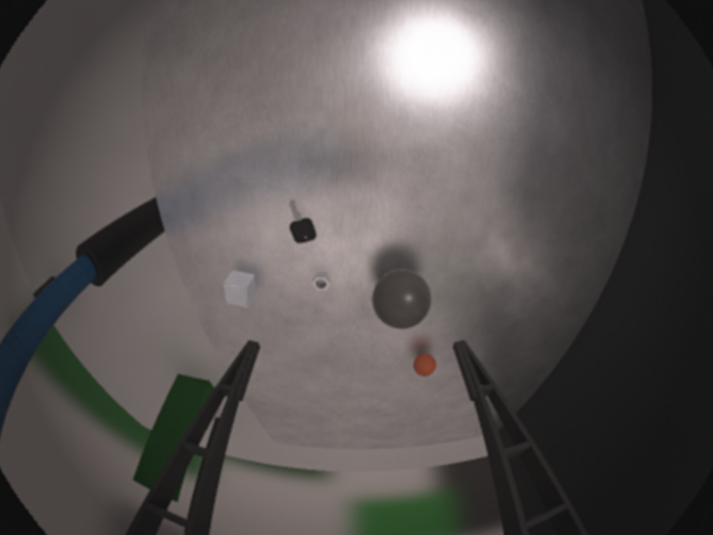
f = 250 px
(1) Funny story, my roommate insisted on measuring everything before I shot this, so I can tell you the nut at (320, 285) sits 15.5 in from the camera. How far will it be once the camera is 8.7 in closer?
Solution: 6.8 in
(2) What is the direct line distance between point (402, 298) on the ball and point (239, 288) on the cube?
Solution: 9.4 in
